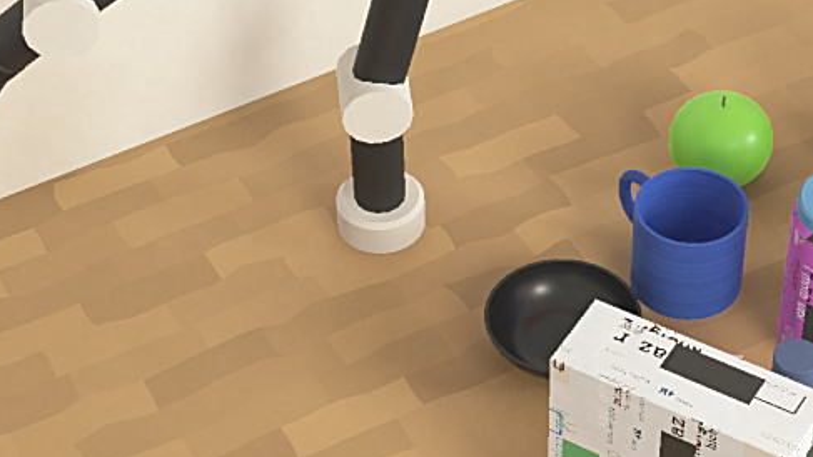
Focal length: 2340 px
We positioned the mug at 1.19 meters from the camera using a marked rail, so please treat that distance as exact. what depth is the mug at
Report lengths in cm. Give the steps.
Distance: about 119.0 cm (as stated)
There's nothing to calculate: the depth is 119.0 cm.
